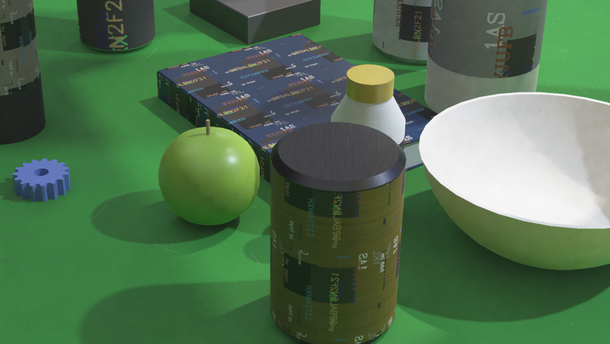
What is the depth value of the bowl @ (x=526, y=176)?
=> approx. 80.1 cm
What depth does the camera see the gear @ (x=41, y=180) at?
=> approx. 78.4 cm
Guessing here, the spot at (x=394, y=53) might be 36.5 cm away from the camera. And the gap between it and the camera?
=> approx. 98.7 cm
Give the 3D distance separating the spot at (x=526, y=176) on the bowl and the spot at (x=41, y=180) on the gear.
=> approx. 33.3 cm
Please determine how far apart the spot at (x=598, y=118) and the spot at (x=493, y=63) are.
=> approx. 10.4 cm
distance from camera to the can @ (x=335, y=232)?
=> approx. 60.9 cm
